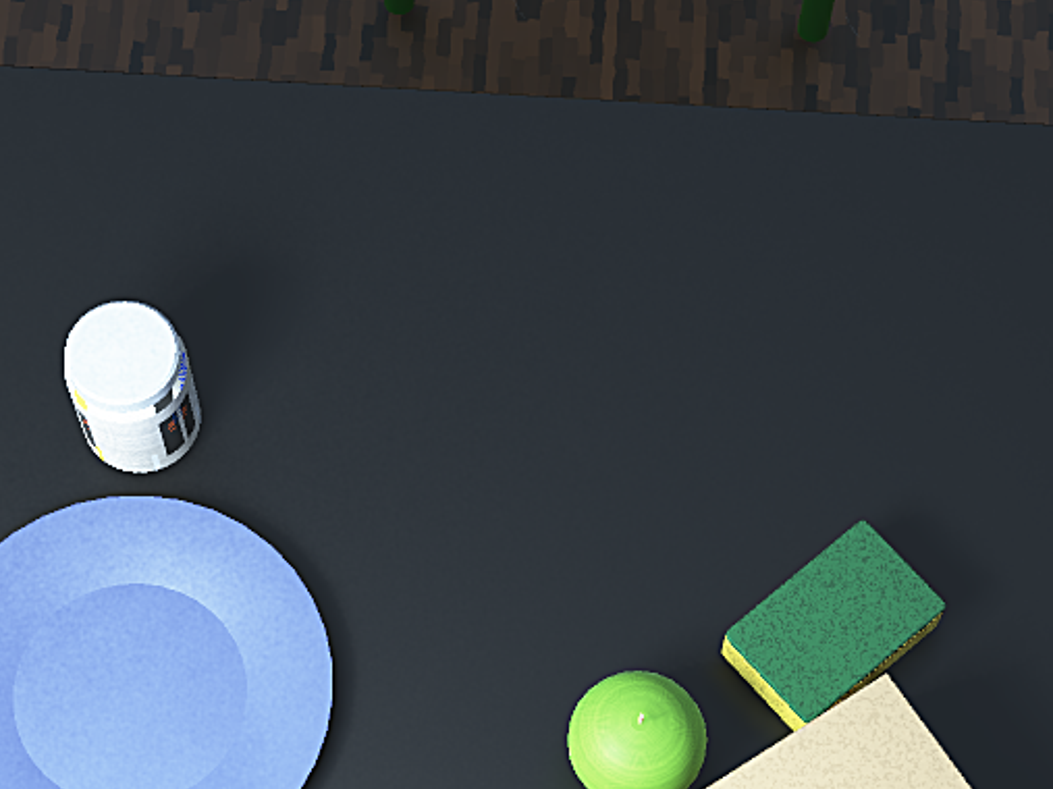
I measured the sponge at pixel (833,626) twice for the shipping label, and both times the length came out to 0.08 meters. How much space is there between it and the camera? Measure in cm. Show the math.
True span ≈ 8.0 cm (given)
Opposite edges: (758, 690), (908, 565)
Apparent span = √((908 - 758)² + (690 - 565)²) = 195 px
Focal length ≈ 2690 px
Distance from the camera = focal length × true span / apparent span = 2690 × 8.0 / 195 = 110.4 cm
